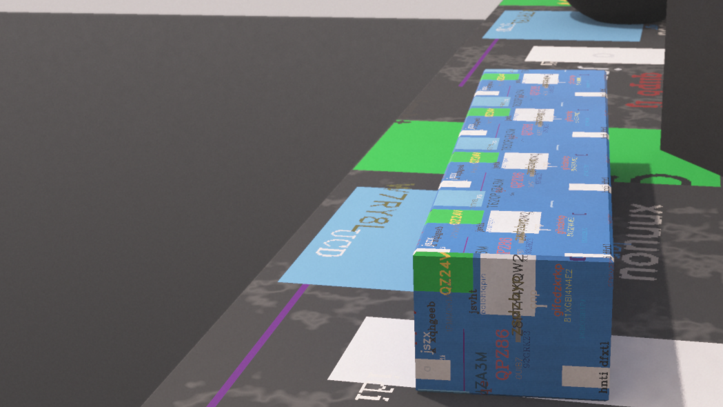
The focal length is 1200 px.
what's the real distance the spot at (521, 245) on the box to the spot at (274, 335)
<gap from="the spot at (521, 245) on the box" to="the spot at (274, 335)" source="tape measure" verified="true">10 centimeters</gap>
10 centimeters
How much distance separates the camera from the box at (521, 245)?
35.5 centimeters
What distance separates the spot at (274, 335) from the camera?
41 centimeters
